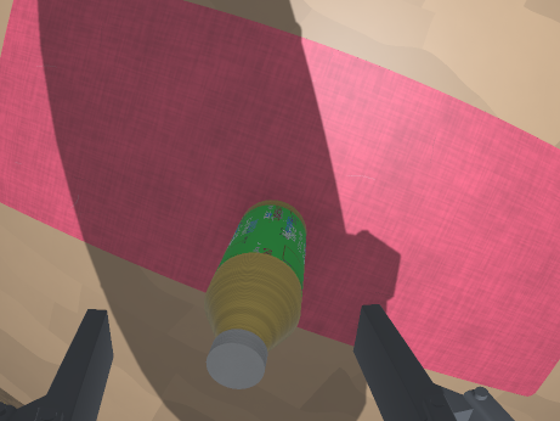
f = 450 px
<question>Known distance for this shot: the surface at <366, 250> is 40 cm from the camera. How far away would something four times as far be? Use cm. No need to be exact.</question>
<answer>160 cm</answer>
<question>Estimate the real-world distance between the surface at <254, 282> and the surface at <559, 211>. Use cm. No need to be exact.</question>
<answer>31 cm</answer>
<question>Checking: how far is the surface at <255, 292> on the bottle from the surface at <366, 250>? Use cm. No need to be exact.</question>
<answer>18 cm</answer>
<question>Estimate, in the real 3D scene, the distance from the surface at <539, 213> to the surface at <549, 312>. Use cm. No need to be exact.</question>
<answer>11 cm</answer>
